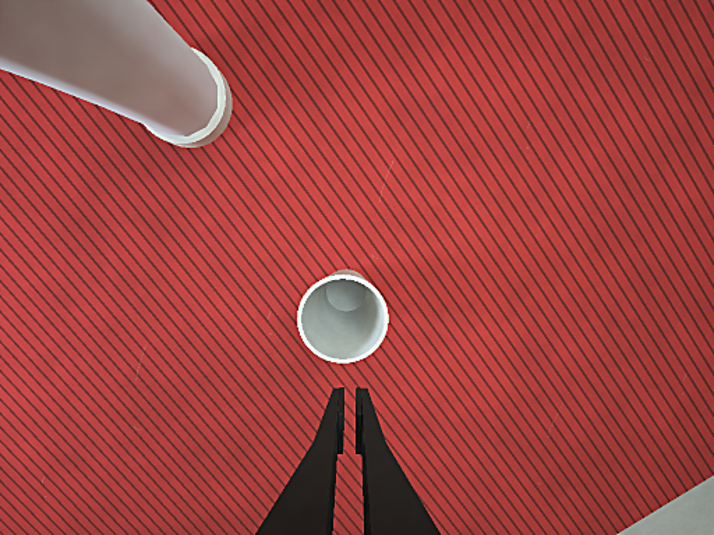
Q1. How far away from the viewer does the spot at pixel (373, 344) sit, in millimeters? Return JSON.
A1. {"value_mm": 253}

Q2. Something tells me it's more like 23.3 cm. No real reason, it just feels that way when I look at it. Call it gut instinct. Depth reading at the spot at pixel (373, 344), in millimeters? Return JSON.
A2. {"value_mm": 253}

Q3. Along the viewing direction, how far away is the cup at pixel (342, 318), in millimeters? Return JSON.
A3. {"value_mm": 332}

